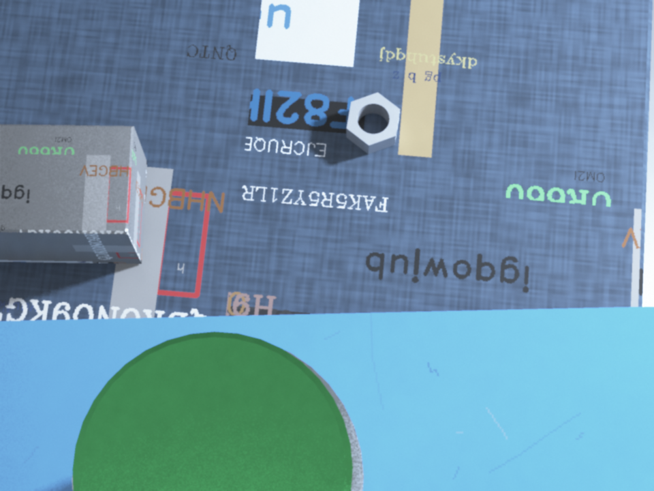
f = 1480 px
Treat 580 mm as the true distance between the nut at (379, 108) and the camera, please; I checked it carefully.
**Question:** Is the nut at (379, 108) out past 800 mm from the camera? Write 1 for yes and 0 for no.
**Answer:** 0

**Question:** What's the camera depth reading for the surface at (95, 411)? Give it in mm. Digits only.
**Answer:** 397

